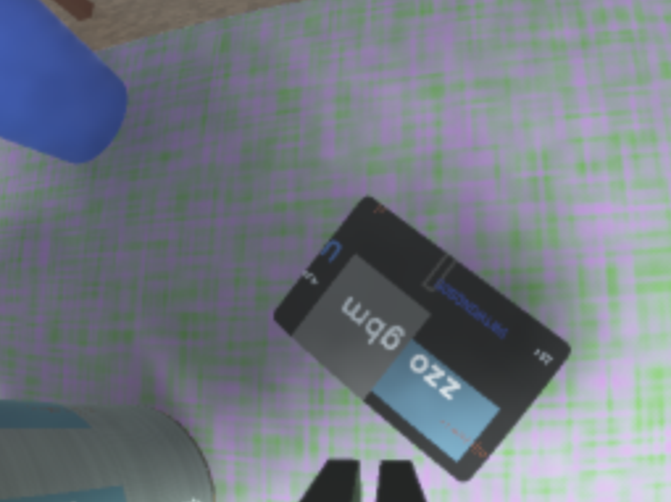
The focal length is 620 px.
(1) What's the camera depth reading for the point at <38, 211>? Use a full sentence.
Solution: The z-distance from the camera to the point at <38, 211> is 26.8 cm.
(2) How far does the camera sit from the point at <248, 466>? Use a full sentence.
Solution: Seen from the camera, the point at <248, 466> lies at a depth of 20.3 cm.
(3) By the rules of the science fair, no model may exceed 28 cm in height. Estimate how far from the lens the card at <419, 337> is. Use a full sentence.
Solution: The range from the camera to the card at <419, 337> is 19.1 cm.
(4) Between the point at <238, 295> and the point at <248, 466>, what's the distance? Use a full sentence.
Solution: Measured point to point, the point at <238, 295> and the point at <248, 466> are 6 cm apart.
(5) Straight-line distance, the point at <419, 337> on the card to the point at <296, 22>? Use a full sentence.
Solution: The Euclidean distance from the point at <419, 337> on the card to the point at <296, 22> measures 13.5 cm.
